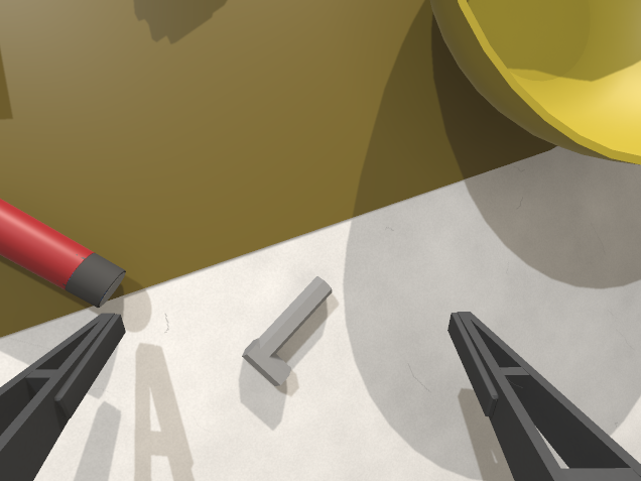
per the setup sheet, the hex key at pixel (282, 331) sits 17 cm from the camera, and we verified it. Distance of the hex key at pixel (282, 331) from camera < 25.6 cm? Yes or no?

Yes

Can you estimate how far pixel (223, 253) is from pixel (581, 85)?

21.7 cm

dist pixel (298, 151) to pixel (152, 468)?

I get 15 cm.

